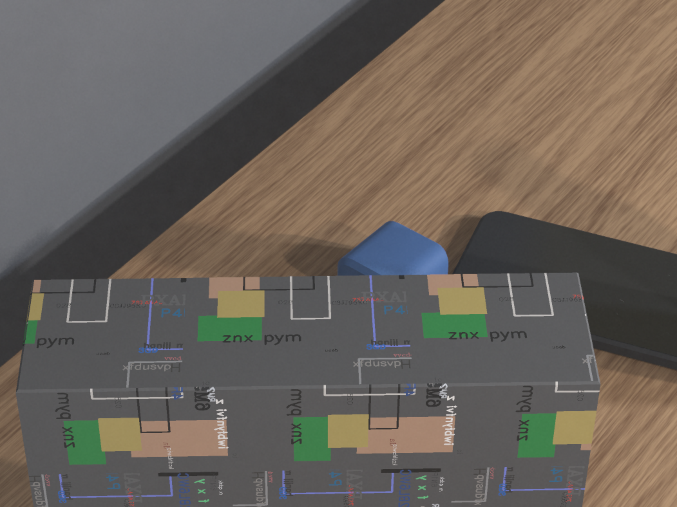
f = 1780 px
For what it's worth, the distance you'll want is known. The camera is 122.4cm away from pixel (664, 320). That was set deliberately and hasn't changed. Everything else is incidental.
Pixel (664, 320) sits 122.4cm from the camera.
